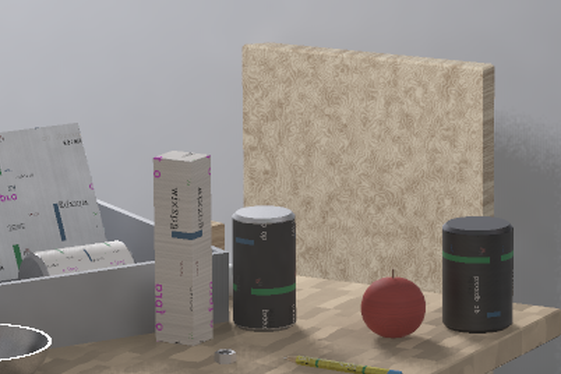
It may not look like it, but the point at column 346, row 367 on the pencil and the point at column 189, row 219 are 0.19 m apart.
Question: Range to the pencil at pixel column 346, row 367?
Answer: 3.66 m

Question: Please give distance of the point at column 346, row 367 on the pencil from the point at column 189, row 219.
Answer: 0.19 m

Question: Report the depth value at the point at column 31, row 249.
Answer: 3.9 m

